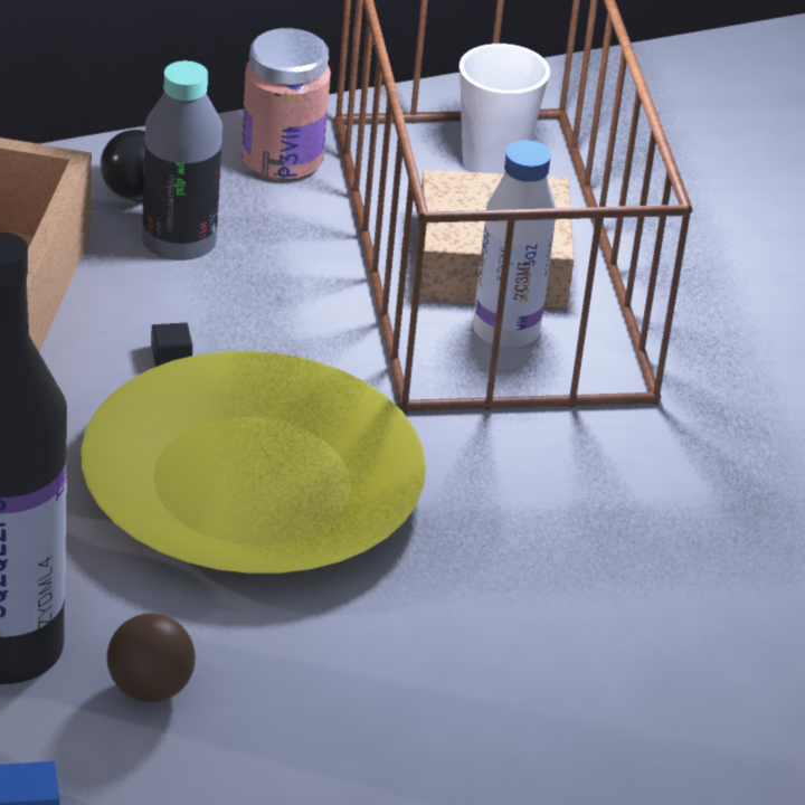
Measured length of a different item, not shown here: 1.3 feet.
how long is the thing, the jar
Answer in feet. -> The true length of the jar, not its pixel size, is 0.4 feet.
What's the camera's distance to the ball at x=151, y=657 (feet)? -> The range from the camera to the ball at x=151, y=657 is 6 feet.
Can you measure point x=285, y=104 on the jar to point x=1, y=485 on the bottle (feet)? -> The Euclidean distance from point x=285, y=104 on the jar to point x=1, y=485 on the bottle measures 1.9 feet.
